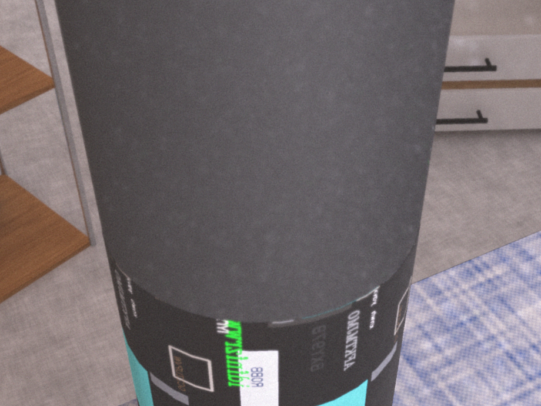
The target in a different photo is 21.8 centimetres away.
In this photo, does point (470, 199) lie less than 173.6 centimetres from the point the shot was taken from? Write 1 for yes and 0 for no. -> 1
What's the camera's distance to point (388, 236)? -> 18.9 centimetres
